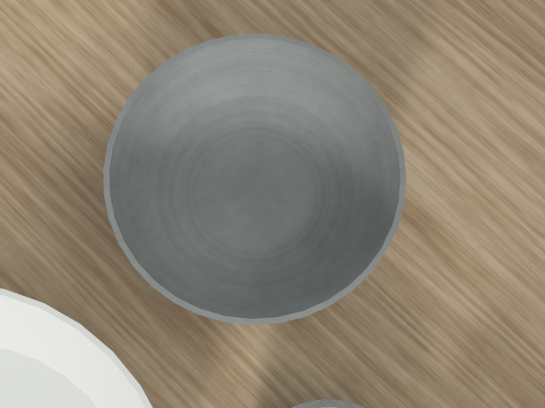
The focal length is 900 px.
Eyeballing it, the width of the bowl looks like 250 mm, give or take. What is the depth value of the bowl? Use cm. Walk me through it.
Physical span ~ 15.3 cm
Edge pixels: (103, 188), (405, 169)
Apparent span = sqrt((405 - 103)**2 + (188 - 169)**2) = 303 px
Depth = focal length * physical span / apparent span = 900 * 15.3 / 303 = 45.4 cm
